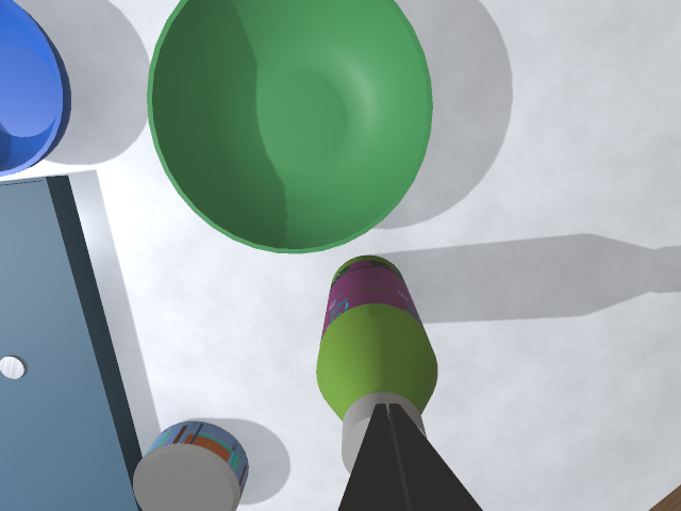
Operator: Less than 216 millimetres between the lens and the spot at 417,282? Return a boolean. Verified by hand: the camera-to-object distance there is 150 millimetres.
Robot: true
